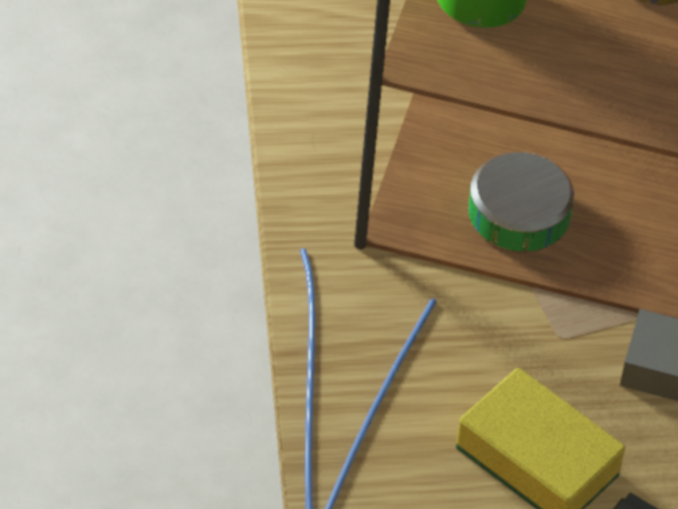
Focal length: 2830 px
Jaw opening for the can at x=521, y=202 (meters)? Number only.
0.08

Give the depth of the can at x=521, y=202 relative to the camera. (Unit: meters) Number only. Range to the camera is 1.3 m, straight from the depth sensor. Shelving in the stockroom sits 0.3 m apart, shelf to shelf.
1.3

